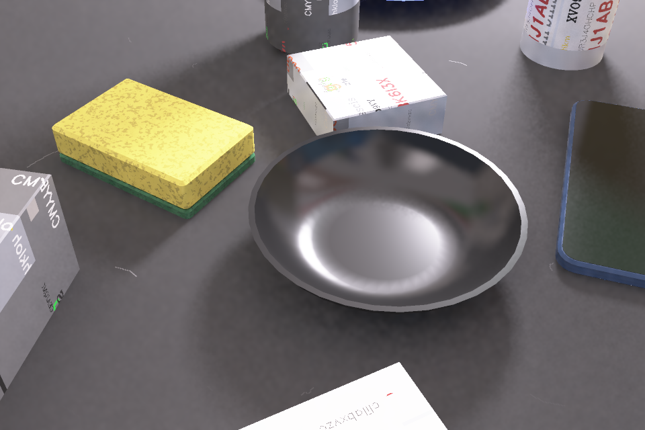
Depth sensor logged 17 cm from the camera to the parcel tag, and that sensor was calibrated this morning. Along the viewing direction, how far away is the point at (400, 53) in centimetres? 46.1
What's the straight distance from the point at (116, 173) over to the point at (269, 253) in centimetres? 11.5
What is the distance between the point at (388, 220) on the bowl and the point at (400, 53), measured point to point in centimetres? 13.2
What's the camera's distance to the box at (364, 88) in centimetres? 43
